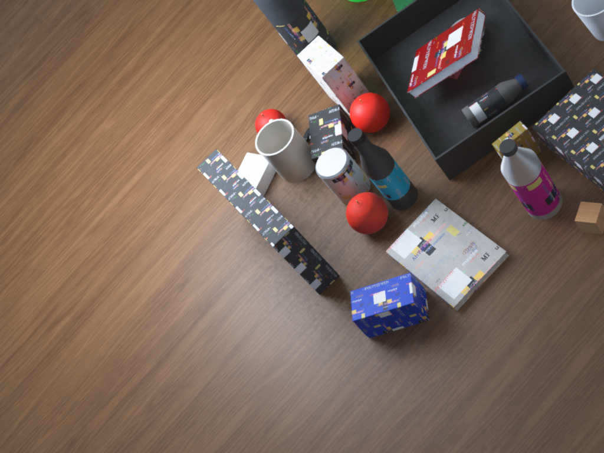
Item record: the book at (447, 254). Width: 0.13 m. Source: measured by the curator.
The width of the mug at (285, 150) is 0.08 m.
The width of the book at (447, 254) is 0.13 m.
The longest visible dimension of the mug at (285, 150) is 0.13 m.
